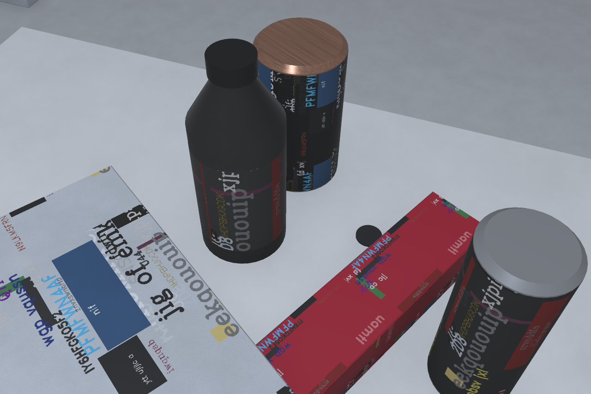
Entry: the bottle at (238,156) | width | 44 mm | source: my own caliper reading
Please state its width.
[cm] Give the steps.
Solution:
Physical size: about 4.4 cm (as stated)
No estimate is needed, so the answer is 4.4 cm.
